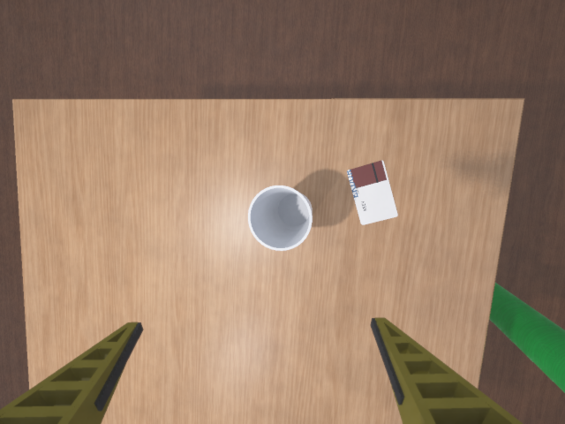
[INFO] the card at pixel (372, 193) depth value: 0.419 m
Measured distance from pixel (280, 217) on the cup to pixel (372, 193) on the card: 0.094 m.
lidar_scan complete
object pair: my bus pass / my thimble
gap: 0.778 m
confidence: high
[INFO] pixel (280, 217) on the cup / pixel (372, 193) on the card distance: 0.094 m
